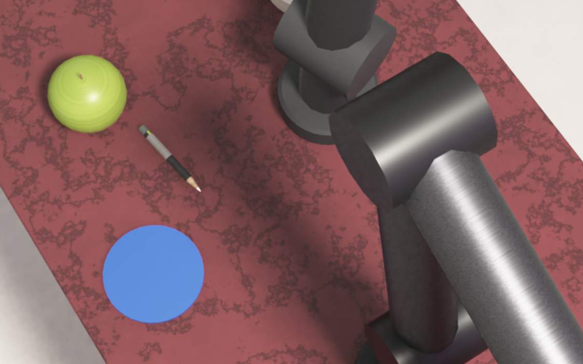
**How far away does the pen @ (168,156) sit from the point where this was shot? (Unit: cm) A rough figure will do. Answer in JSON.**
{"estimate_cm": 117}

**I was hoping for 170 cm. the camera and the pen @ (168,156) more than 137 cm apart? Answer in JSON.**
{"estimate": false}

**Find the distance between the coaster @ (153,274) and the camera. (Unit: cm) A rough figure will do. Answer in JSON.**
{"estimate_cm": 113}

